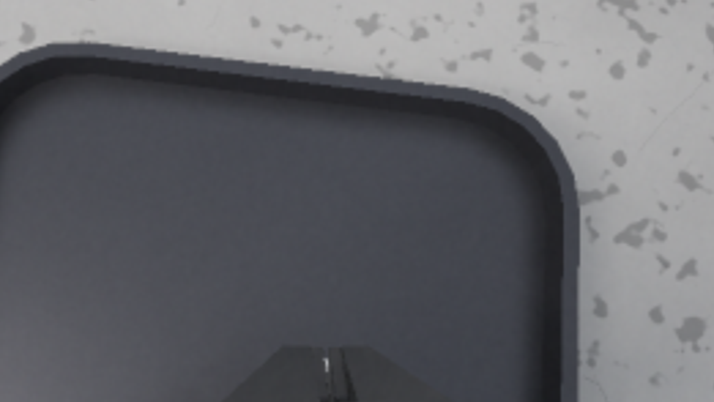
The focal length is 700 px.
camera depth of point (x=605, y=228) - 22 centimeters.
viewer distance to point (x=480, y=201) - 21 centimeters.
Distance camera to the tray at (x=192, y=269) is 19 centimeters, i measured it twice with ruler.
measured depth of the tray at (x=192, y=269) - 19 centimeters.
